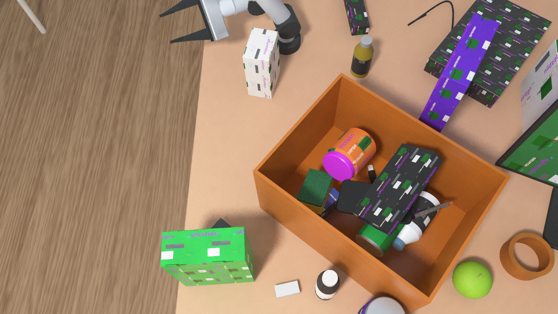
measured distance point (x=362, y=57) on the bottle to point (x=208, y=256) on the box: 65.4 centimetres
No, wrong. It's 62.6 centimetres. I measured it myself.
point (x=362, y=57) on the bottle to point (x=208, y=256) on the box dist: 62.6 centimetres
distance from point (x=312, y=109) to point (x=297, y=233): 27.2 centimetres
